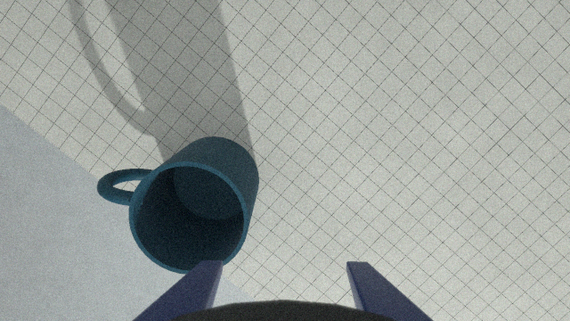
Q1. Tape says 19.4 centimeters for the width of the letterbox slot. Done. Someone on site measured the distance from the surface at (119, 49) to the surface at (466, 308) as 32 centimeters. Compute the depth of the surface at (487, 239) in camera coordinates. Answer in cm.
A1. 29.4 centimeters.

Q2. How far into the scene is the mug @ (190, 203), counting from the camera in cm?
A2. 28.6 centimeters.

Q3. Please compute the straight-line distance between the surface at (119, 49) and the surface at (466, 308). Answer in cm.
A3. 32 centimeters.

